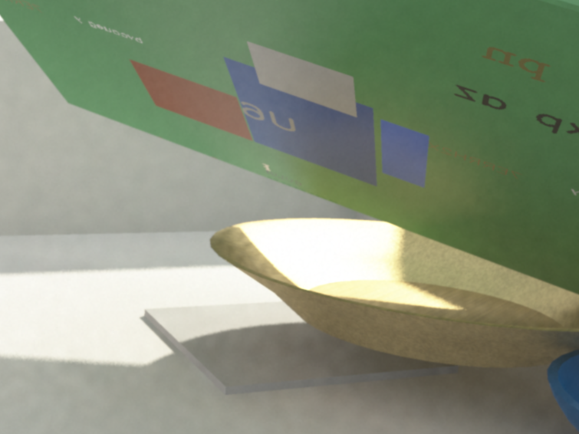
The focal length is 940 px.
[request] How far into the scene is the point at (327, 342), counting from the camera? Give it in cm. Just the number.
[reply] 36.1
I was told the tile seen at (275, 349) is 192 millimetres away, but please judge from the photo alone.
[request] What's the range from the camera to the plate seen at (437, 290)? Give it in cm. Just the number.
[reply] 38.1
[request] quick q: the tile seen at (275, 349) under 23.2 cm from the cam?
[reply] No.
